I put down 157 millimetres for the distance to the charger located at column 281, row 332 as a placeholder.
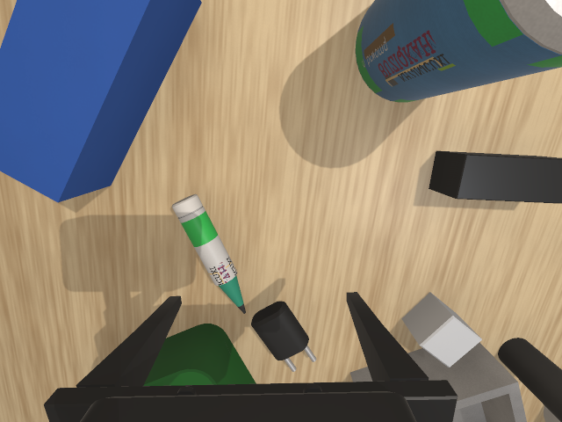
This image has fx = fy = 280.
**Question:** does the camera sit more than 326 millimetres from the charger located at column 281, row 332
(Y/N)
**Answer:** N

